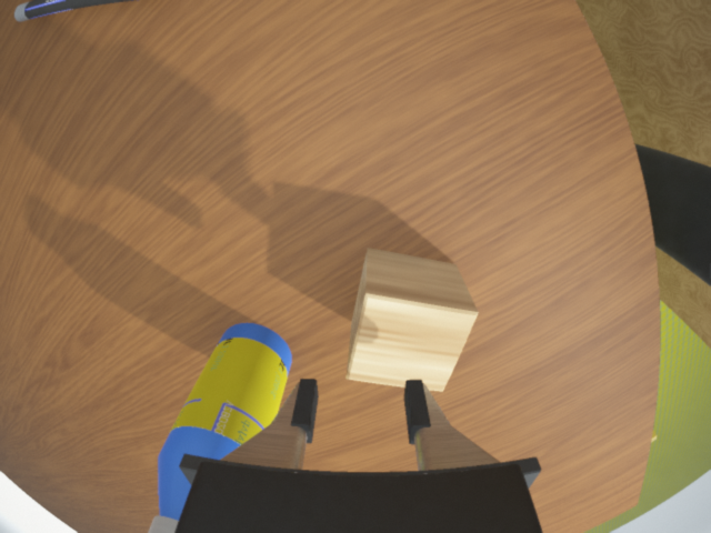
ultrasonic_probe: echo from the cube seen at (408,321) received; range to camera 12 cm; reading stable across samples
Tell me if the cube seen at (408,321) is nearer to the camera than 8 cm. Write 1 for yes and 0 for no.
0

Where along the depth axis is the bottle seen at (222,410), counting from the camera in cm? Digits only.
12

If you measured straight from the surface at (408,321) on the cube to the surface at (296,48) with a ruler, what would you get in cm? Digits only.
11

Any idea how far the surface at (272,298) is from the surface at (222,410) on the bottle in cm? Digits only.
6

